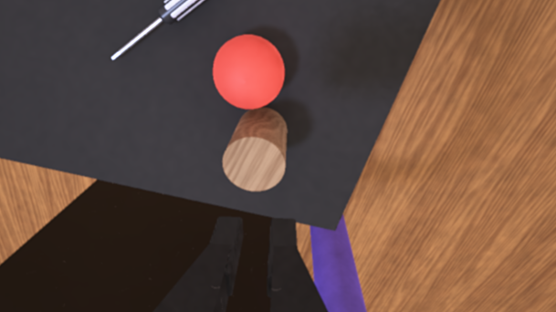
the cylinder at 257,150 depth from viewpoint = 206 millimeters
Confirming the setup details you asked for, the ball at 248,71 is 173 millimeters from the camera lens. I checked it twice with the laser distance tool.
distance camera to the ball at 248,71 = 173 millimeters
